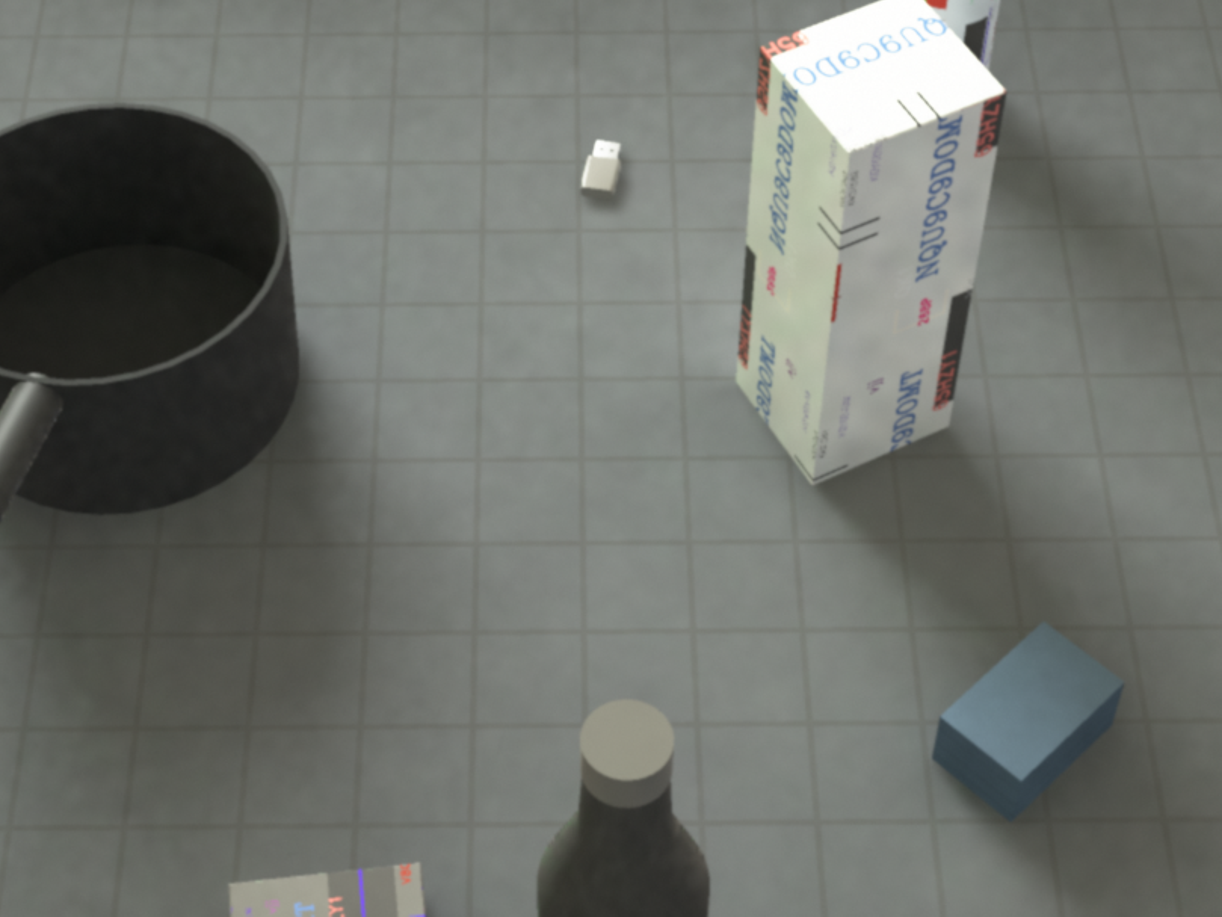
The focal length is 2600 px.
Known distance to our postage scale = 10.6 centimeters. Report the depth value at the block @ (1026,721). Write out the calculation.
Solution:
Real size ≈ 7.5 cm
Opposite edges: (962, 781), (1091, 658)
Size in pixels = √((1091 - 962)² + (781 - 658)²) = 178 px
Depth = focal length × real size / size in pixels = 2600 × 7.5 / 178 = 109.6 cm
